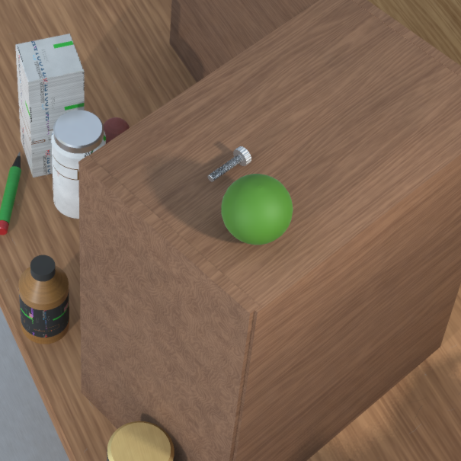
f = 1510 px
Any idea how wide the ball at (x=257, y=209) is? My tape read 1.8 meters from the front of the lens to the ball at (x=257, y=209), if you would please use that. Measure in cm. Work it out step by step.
Distance from the camera = 180.0 cm (from the question)
Endpoints: (231, 184), (281, 234)
Apparent span = sqrt((281 - 231)**2 + (234 - 184)**2) = 71 px
Actual span = distance from the camera * apparent span / focal length = 180.0 * 71 / 1510 = 8.5 cm
